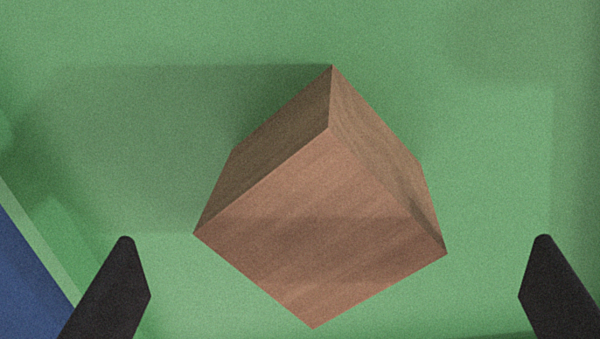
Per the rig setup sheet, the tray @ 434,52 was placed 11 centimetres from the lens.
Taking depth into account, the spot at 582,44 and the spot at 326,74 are 6 centimetres apart.
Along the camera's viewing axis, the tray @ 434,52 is 11 centimetres out.
